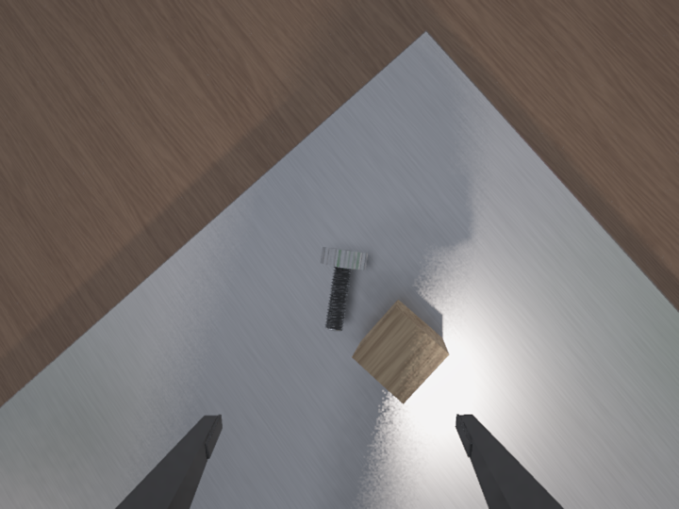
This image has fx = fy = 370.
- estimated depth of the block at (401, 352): 0.268 m
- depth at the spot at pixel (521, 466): 0.124 m
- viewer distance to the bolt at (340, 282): 0.302 m
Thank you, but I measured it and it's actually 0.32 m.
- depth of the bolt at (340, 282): 0.32 m
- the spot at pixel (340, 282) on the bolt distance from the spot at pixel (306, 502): 0.218 m
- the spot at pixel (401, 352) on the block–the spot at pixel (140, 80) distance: 1.286 m
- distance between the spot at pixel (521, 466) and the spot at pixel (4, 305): 1.678 m
